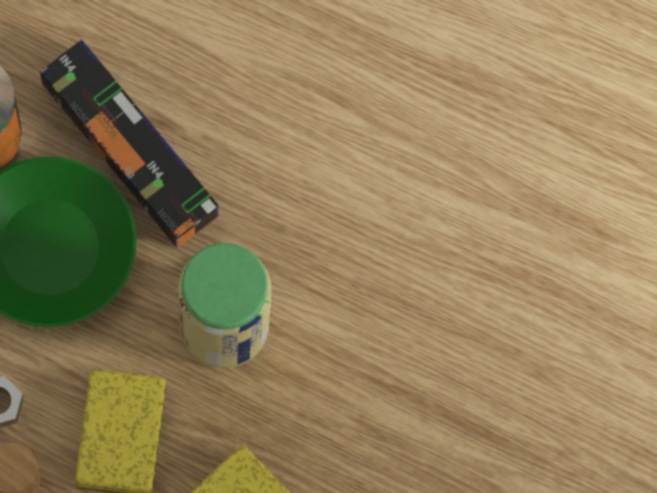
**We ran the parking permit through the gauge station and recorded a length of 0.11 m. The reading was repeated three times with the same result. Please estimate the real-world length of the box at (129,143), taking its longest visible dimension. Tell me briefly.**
around 0.19 m

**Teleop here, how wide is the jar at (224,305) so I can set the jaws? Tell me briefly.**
0.07 m, roughly.

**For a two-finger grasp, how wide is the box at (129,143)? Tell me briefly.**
Just about 0.05 m.

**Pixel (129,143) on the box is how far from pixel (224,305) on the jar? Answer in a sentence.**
It's about 0.22 m.

